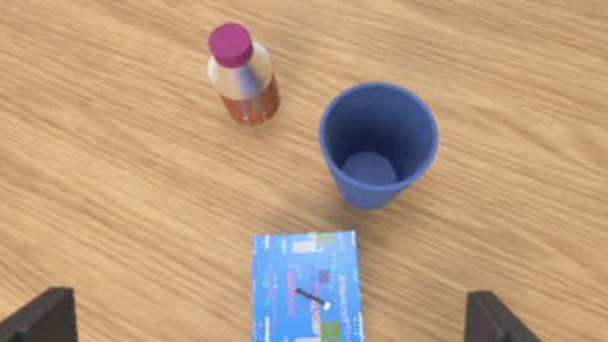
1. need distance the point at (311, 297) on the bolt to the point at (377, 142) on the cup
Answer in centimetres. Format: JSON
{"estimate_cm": 13.2}
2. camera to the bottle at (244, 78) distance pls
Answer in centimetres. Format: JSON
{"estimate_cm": 29.7}
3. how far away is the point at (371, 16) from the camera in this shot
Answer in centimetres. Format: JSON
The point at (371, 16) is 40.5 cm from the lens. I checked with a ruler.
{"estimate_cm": 40.5}
